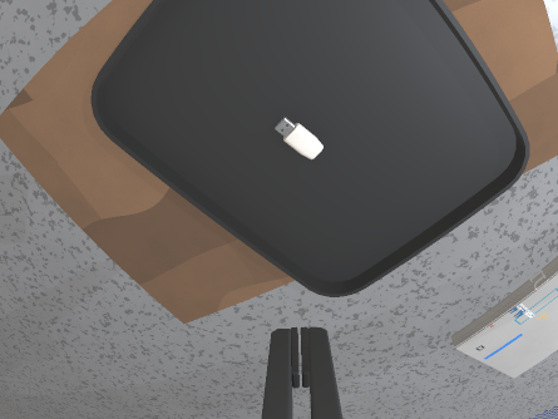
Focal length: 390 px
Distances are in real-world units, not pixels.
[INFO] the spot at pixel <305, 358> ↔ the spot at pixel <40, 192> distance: 21.4 centimeters.
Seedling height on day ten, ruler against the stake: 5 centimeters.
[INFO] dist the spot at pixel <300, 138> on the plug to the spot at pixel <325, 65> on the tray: 3.8 centimeters.
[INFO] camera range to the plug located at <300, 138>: 19 centimeters.
